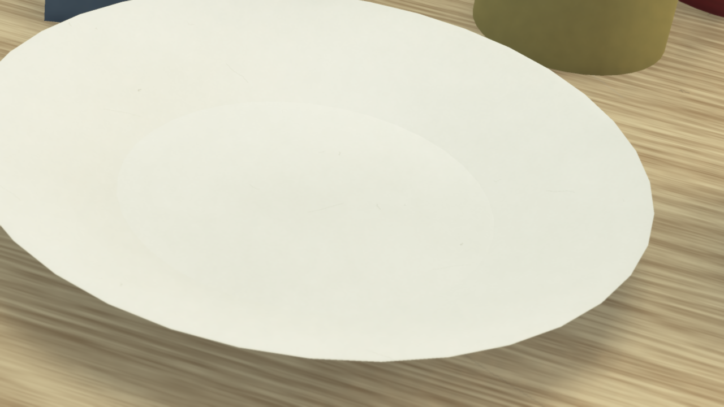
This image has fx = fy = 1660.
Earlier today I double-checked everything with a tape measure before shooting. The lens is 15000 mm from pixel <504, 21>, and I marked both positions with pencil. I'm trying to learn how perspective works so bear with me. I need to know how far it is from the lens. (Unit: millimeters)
Roughly 487 mm. The 15000 mm figure must have the wrong number or unit.
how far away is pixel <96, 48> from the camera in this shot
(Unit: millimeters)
426 mm
